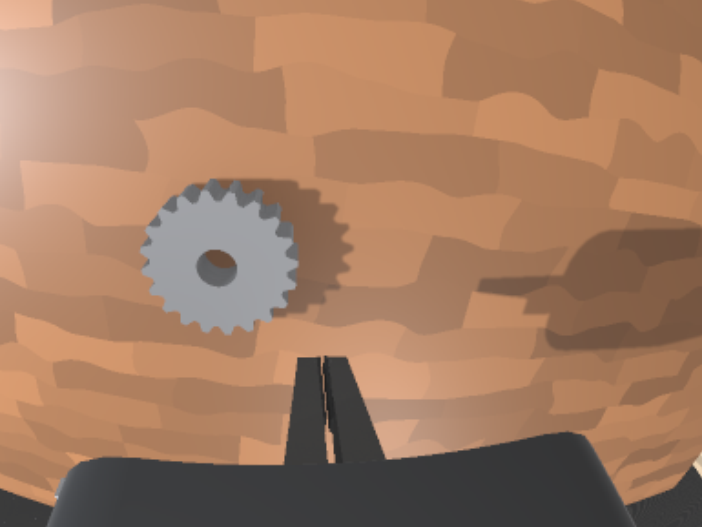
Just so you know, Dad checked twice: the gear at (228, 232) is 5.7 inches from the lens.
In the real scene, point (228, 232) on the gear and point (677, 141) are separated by 8.2 inches, point to point.
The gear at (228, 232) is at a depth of 5.7 inches.
